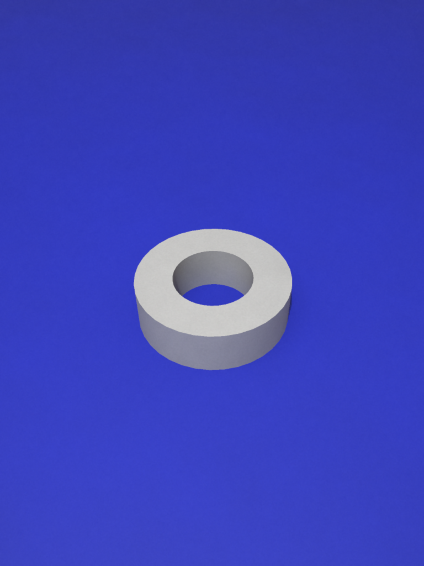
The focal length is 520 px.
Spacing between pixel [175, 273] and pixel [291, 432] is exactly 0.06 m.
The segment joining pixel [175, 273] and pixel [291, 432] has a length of 0.06 m.
